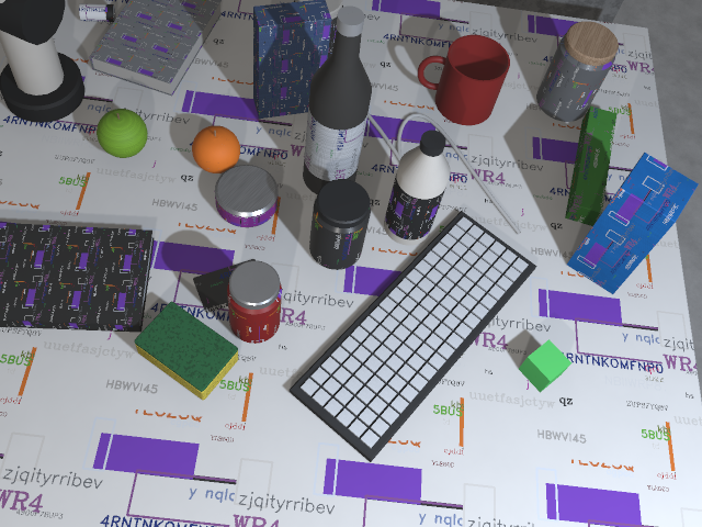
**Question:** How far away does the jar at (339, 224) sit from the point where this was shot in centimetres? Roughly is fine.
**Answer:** 96

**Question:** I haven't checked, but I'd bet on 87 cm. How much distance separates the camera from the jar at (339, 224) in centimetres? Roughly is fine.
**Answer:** 96

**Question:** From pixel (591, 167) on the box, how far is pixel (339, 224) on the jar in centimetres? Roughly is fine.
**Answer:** 42

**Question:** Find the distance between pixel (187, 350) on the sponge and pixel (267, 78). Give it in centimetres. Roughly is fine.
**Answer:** 40

